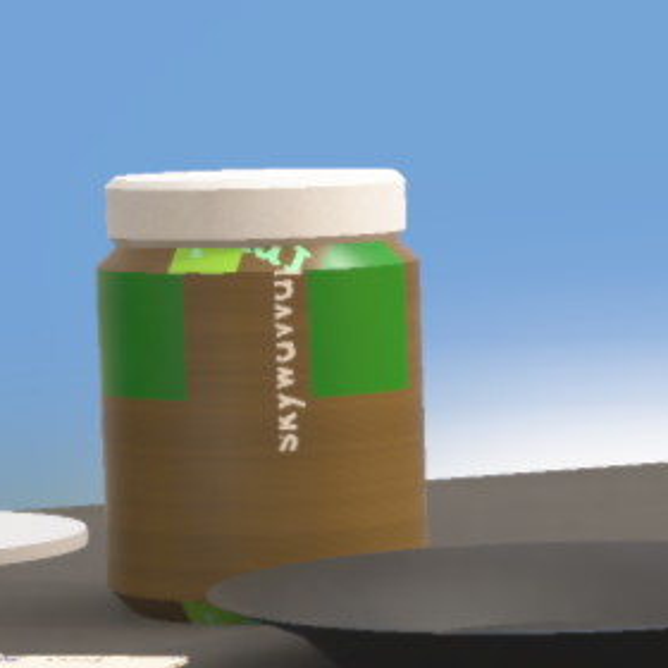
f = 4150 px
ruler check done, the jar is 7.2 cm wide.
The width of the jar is 7.2 cm.
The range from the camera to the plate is 89.2 cm.
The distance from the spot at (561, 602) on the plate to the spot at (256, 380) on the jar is 8.4 cm.
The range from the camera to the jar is 90.8 cm.
